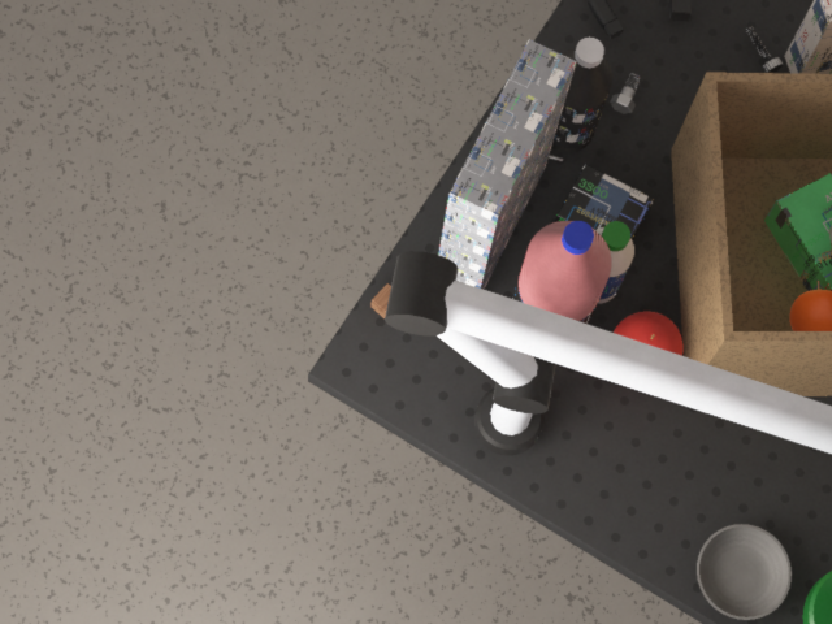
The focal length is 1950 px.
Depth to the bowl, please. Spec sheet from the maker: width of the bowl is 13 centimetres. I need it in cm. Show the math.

Actual size ≈ 13.0 cm (given)
Opposite edges: (709, 538), (777, 606)
Size in pixels = √((777 - 709)² + (606 - 538)²) = 96 px
Depth = focal length × actual size / size in pixels = 1950 × 13.0 / 96 = 264.1 cm
